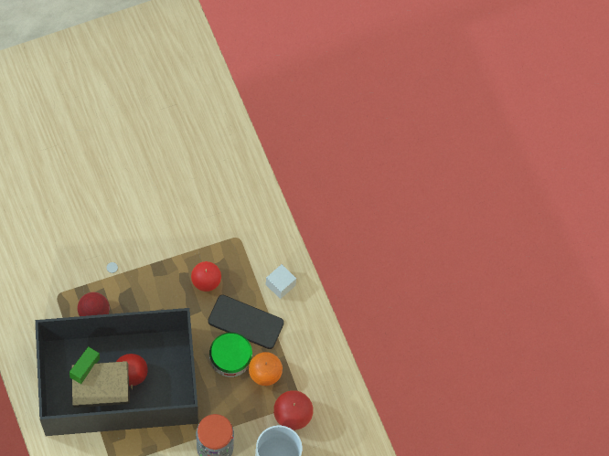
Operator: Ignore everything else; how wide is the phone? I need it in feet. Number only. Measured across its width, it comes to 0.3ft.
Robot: 0.3
